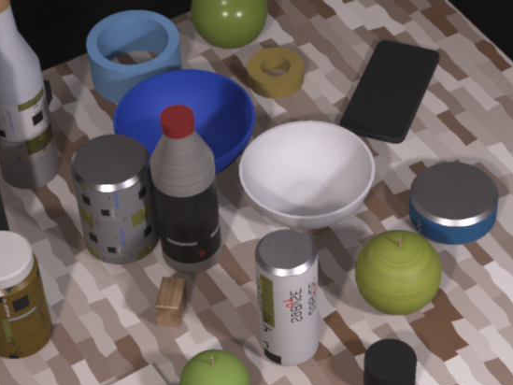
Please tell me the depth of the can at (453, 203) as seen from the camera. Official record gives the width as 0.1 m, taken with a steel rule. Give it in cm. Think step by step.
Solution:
Real size: about 10.0 cm (your figure)
Opposite edges: (409, 203), (497, 203)
Apparent size = 497 - 409 = 88 px
Focal length: about 1500 px
Depth = focal length * real size / apparent size = 1500 * 10.0 / 88 = 170.5 cm
